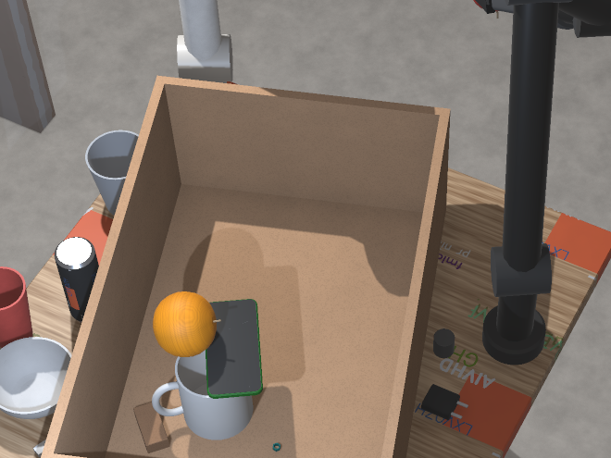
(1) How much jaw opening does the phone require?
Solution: Roughly 0.07 m.
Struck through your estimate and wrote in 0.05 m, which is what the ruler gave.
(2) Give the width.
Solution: 0.05 m
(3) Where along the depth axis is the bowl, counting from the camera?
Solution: The depth is 1.6 m.
